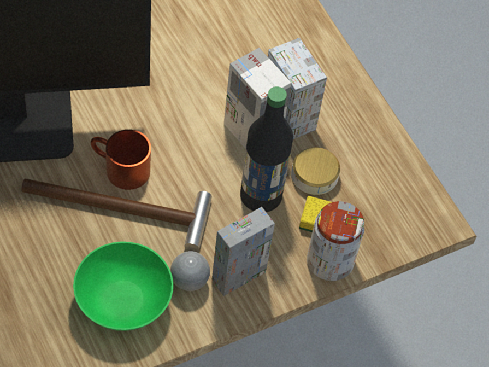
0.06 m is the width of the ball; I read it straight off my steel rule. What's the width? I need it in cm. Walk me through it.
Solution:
Physical size = 6.0 cm (as stated)
No estimate is needed, so the answer is 6.0 cm.
